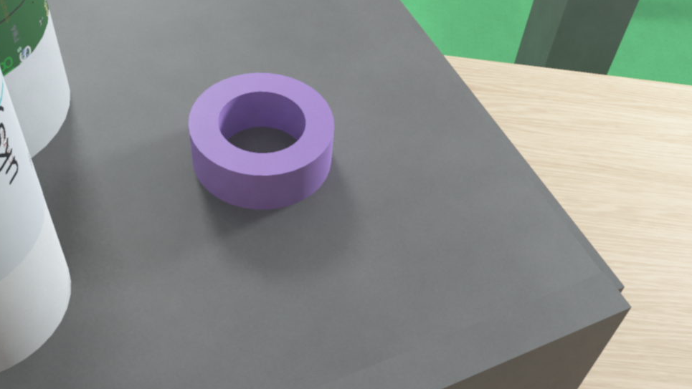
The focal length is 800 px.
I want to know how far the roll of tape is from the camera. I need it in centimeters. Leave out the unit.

28.1

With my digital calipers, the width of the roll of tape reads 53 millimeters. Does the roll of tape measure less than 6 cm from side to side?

Yes

